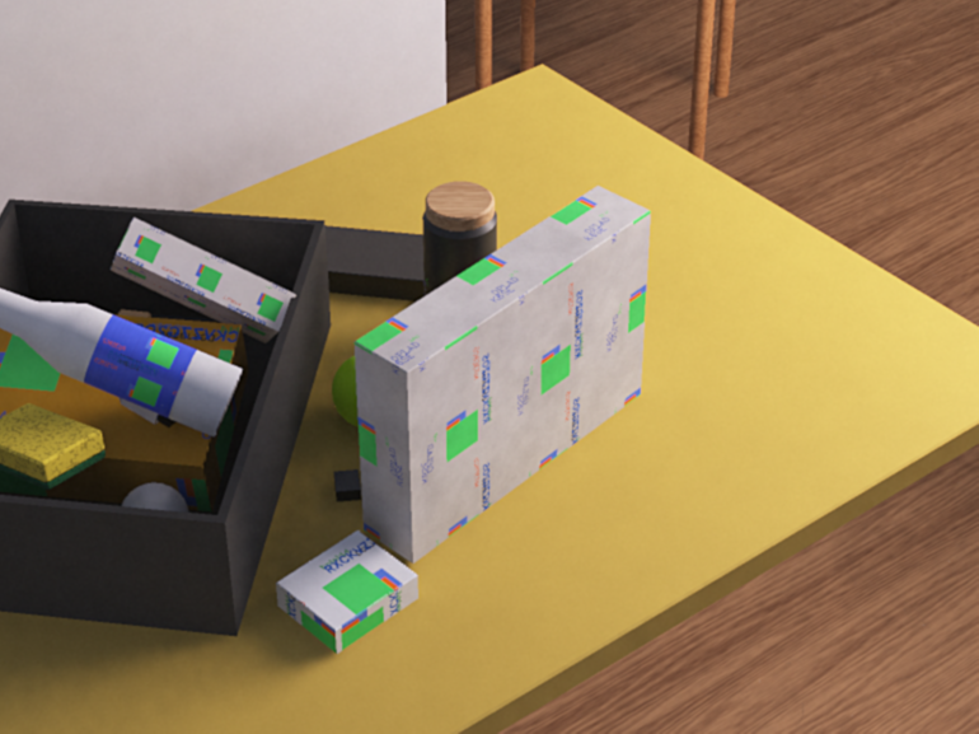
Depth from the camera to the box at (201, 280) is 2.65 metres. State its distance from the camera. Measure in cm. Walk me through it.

Depth = 265.0 cm (from the question)
No estimate is needed, so the answer is 265.0 cm.
